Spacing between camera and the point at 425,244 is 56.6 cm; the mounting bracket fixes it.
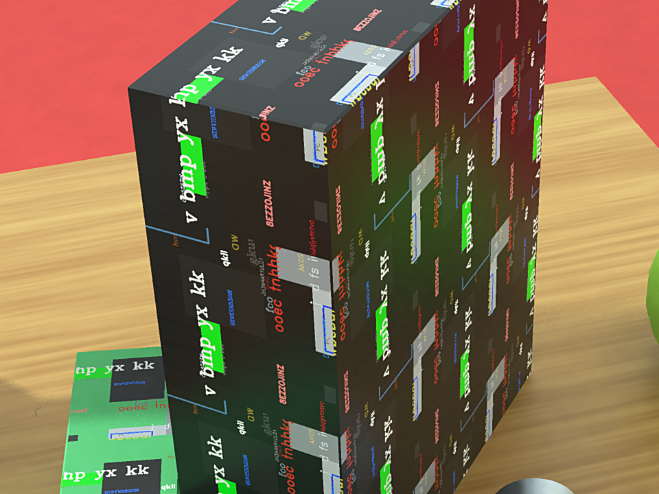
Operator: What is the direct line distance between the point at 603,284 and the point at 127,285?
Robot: Approx. 25.1 cm.
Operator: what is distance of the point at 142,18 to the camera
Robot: Approx. 296.8 cm.
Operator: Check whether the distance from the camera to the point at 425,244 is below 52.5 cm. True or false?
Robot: False.
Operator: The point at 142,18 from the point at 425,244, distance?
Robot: Approx. 247.5 cm.
